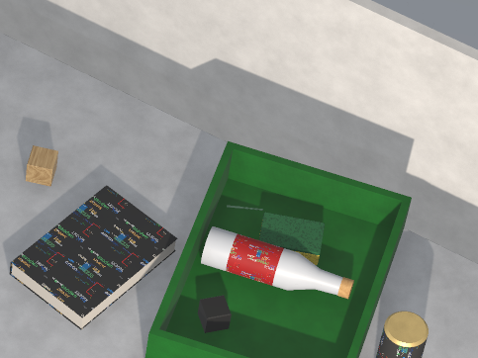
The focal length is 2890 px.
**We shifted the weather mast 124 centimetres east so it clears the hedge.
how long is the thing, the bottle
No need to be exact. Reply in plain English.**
It's about 23 centimetres long.

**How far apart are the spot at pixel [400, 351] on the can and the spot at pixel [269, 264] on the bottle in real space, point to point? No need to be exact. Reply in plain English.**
It comes to 27 centimetres.

